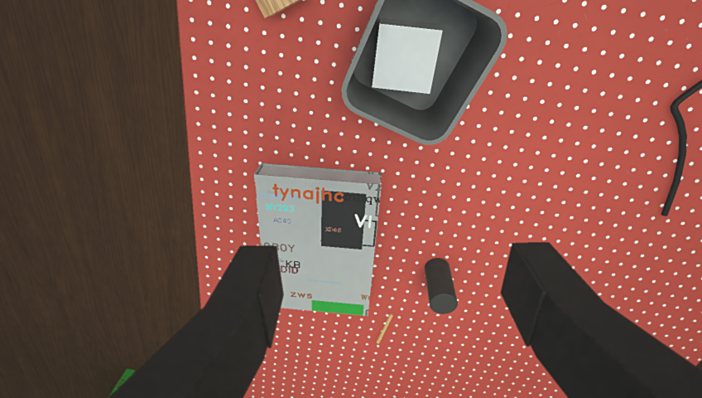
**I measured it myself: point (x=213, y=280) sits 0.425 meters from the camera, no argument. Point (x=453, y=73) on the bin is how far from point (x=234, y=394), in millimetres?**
267 millimeters

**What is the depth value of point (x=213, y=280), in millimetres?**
425 millimeters

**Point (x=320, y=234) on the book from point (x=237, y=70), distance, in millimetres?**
159 millimeters

